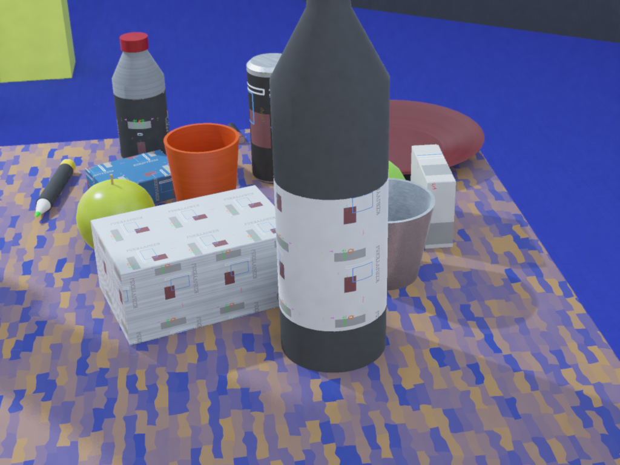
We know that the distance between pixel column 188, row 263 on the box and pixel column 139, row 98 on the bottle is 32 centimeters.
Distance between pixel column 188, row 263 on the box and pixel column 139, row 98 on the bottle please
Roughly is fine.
32 centimeters
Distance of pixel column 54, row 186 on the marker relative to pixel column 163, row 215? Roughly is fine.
23 centimeters
